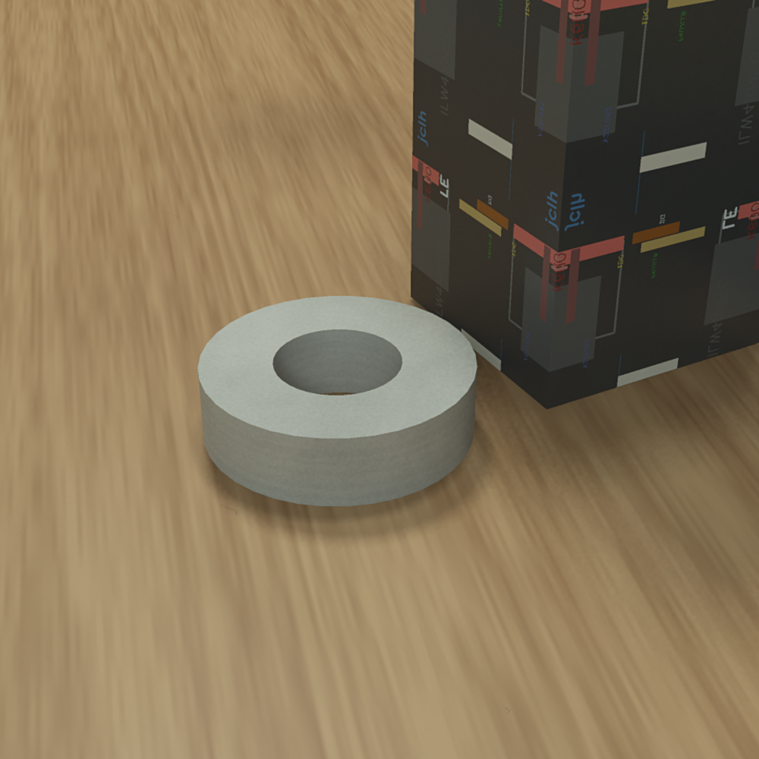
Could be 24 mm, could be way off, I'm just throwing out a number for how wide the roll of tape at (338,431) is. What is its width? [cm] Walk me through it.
Depth: about 32.8 cm
Edge pixels: (200, 401), (475, 401)
Span in pixels = 475 - 200 = 275 px
Focal length: about 1370 px
True span = depth * span in pixels / focal length = 32.8 * 275 / 1370 = 6.6 cm
